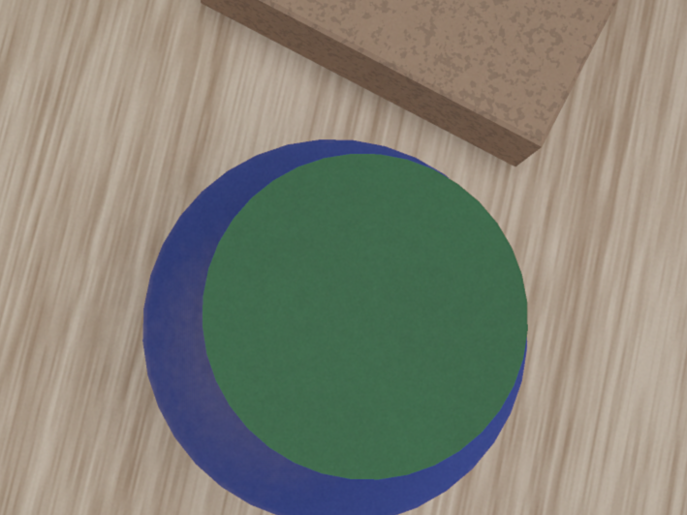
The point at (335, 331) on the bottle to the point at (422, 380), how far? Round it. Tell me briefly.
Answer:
approx 1 centimeter
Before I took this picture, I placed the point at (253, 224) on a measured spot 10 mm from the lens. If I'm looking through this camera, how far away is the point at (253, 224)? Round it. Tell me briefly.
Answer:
That 10 mm doesn't fit this picture. I'd estimate 10 centimeters.
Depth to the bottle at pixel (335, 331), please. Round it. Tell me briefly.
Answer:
Roughly 10 centimeters.
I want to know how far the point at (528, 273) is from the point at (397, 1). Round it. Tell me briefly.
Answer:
They're about 6 centimeters apart.
